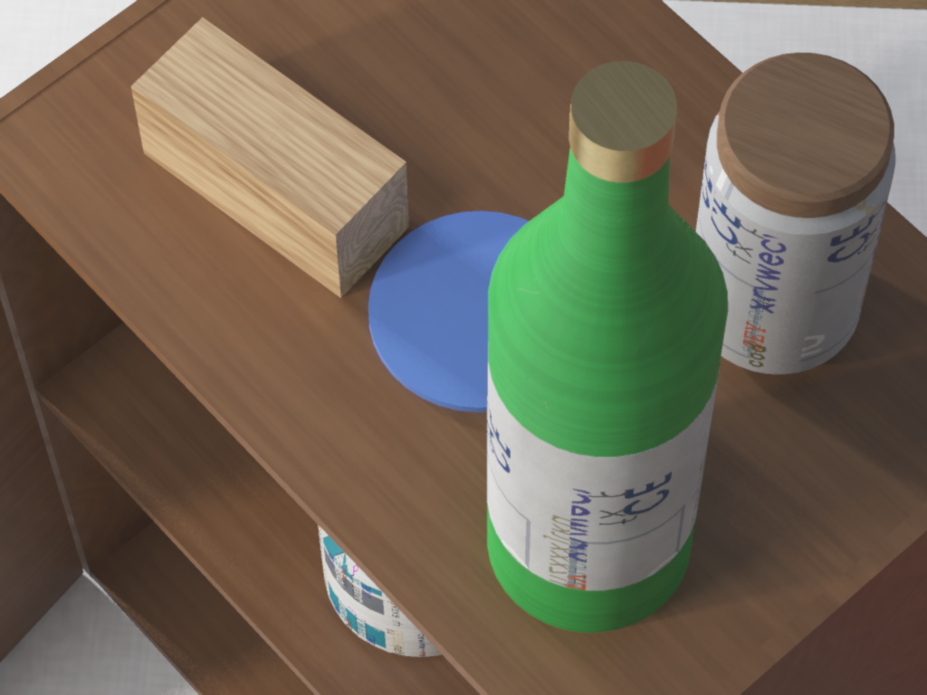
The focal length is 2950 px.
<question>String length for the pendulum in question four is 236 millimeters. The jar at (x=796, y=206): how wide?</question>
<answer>Maybe 65 millimeters.</answer>
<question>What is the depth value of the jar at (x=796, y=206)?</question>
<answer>I'd say 1015 millimeters.</answer>
